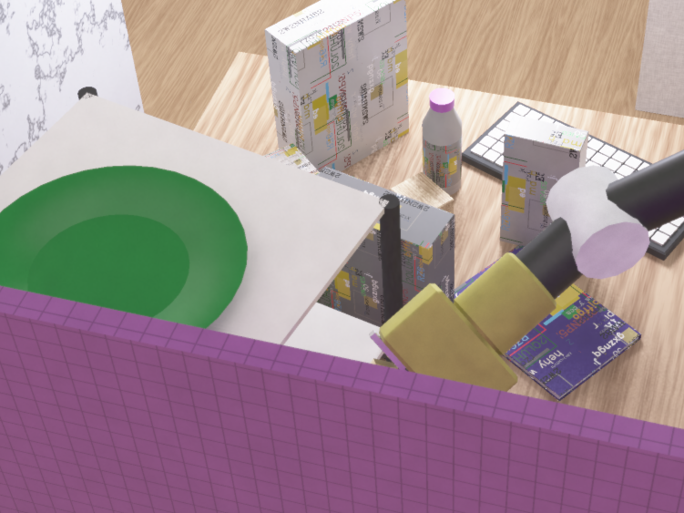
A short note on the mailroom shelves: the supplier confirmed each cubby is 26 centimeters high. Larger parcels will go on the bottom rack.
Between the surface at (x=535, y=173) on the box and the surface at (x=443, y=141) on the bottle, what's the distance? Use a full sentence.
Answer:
The surface at (x=535, y=173) on the box and the surface at (x=443, y=141) on the bottle are 14 centimeters apart.
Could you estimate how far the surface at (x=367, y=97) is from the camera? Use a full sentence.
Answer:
The distance from the camera to the surface at (x=367, y=97) is 175 centimeters.
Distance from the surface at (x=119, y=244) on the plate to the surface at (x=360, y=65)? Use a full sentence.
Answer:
Measured in 3D, the distance from the surface at (x=119, y=244) on the plate to the surface at (x=360, y=65) is 58 centimeters.
